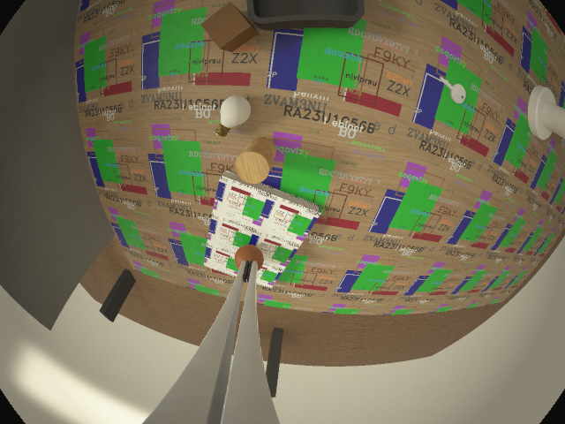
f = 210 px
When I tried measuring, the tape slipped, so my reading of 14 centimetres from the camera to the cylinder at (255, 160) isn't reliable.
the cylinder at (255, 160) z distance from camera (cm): 18.6
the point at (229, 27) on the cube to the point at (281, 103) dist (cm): 9.7
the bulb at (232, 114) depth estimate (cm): 18
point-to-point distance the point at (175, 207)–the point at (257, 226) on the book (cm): 13.8
